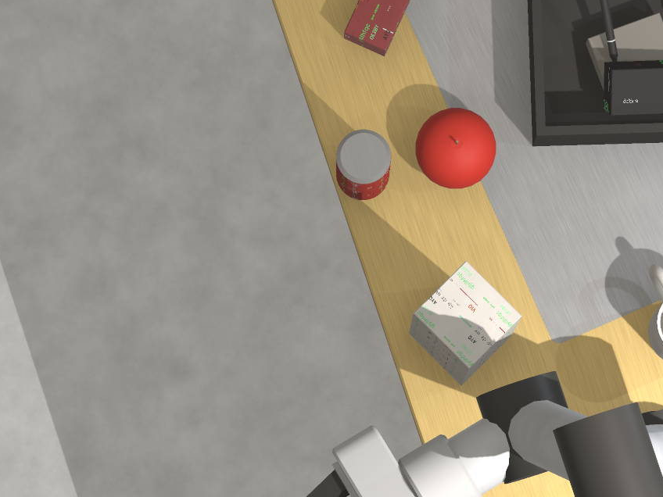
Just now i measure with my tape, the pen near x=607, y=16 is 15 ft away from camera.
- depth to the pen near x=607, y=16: 15 ft
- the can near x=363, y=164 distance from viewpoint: 14.7 ft
